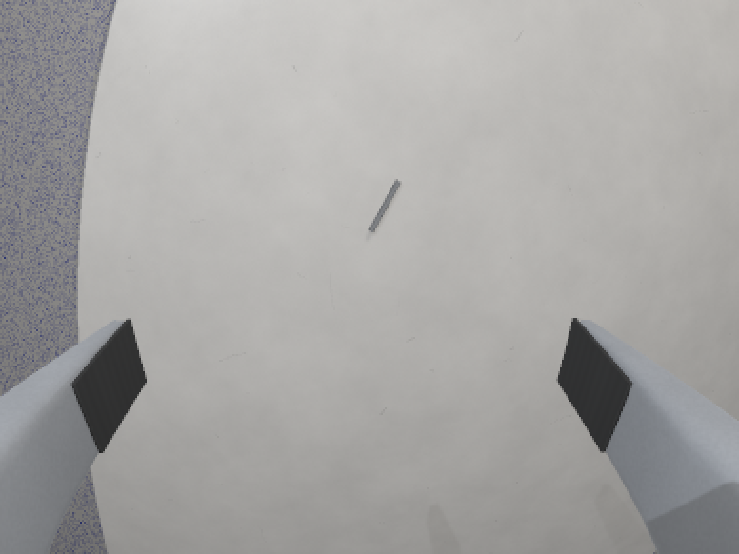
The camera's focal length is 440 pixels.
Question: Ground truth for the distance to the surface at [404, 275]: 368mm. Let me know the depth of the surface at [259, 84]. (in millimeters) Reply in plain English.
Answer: 300mm from the camera.

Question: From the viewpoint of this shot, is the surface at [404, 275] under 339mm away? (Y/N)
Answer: N

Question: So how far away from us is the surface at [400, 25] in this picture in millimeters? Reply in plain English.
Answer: Depth: 292mm.

